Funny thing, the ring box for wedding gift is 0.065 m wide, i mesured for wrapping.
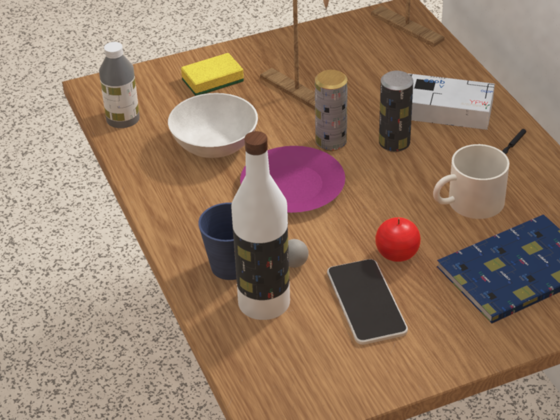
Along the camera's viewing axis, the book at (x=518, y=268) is 1.8 m out.
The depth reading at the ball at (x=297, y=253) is 1.8 m.
